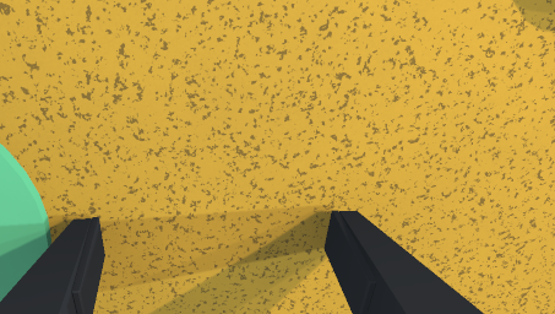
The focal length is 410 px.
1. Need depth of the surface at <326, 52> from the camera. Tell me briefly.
Depth: 11.9 centimetres.
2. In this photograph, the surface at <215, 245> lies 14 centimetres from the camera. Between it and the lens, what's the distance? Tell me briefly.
It's 14 centimetres, as stated.
